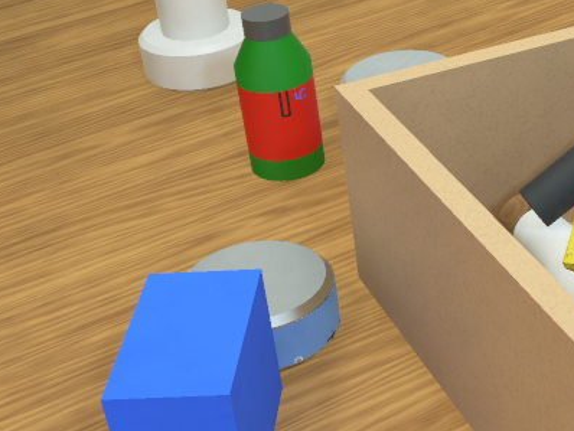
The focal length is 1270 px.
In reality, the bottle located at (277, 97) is 4.7 centimeters wide.
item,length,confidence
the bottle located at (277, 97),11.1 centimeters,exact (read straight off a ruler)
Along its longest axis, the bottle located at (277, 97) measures 11.1 centimeters.
